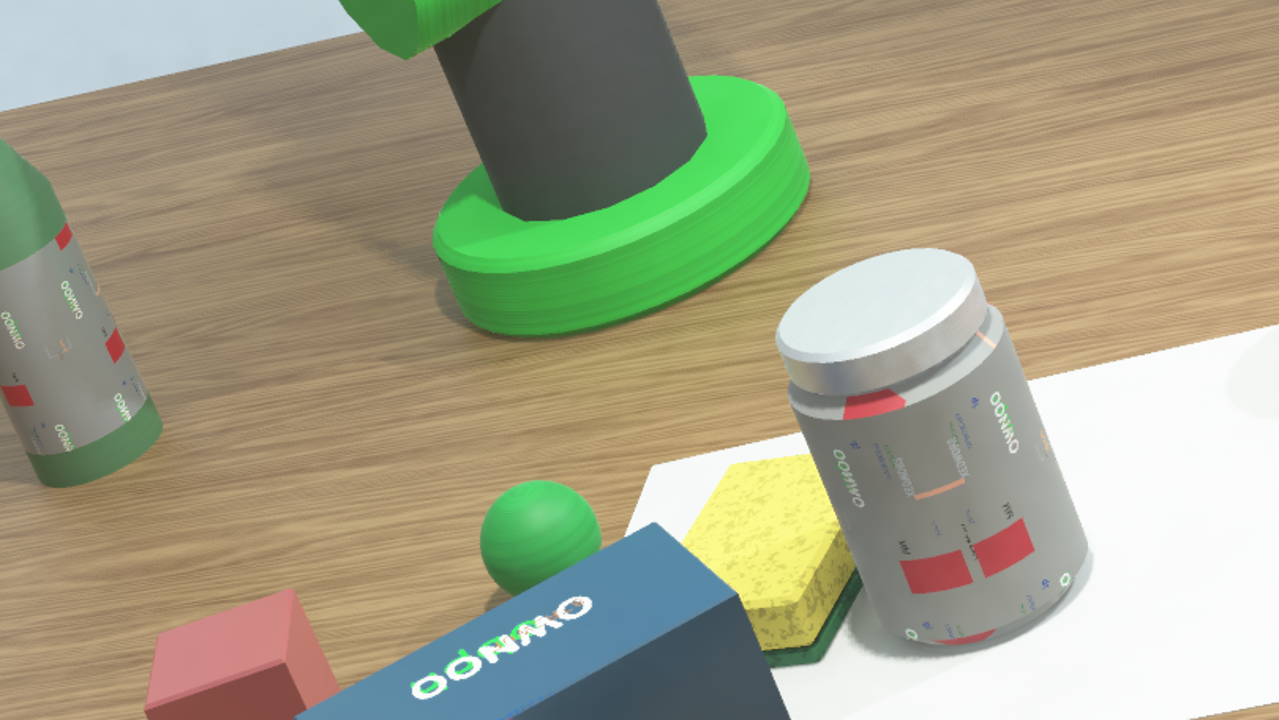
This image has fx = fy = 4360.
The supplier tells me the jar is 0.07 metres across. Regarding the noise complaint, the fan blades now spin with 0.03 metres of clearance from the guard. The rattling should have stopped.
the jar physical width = 0.07 metres.
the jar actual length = 0.12 metres.
